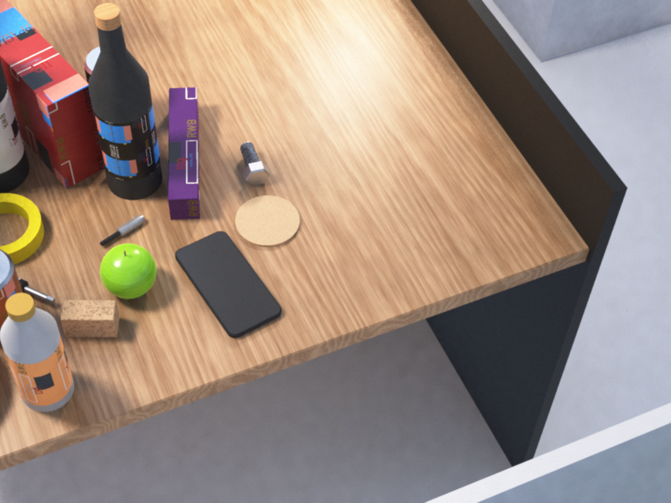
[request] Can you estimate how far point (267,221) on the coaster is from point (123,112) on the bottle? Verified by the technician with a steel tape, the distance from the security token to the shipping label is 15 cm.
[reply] 25 cm
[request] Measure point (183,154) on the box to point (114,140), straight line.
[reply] 12 cm
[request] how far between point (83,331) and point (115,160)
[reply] 24 cm
